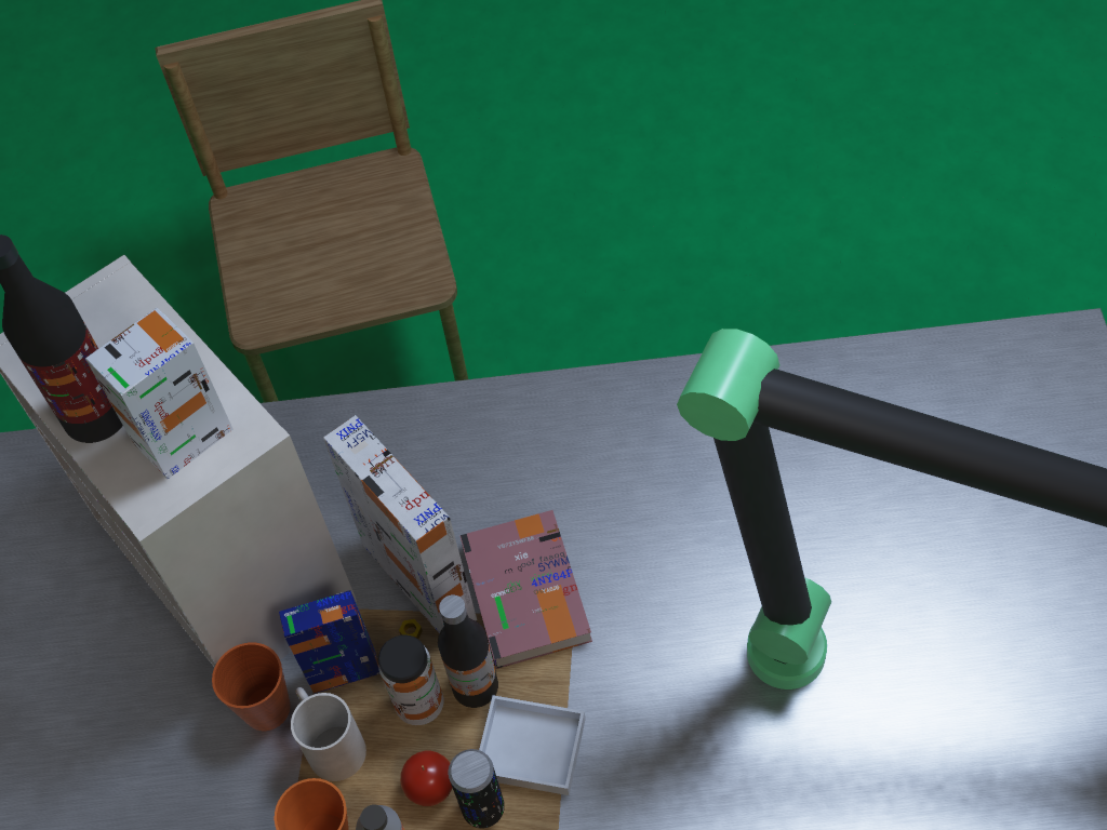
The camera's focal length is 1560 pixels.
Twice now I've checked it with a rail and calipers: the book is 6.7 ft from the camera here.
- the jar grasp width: 0.2 ft
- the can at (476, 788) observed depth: 5.9 ft
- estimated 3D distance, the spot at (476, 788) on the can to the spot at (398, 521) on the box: 1.1 ft
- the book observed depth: 6.7 ft
